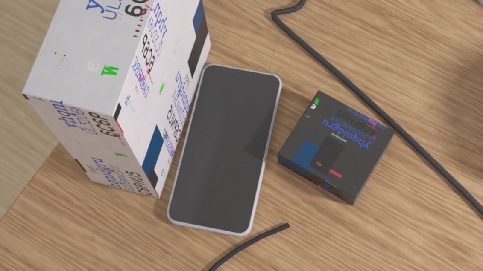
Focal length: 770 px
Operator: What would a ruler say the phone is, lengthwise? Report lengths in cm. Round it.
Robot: 15
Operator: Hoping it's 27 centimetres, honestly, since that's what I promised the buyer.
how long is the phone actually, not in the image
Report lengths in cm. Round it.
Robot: 15
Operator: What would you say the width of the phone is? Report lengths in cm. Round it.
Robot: 7
